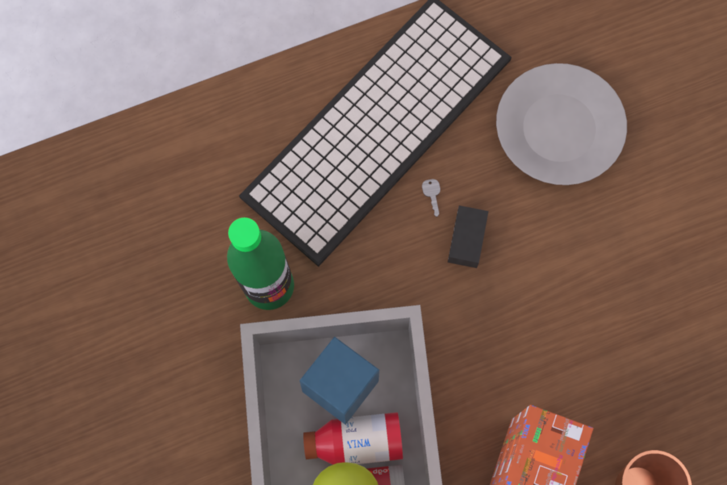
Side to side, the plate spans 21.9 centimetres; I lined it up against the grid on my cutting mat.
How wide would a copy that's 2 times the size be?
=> 43.8 centimetres
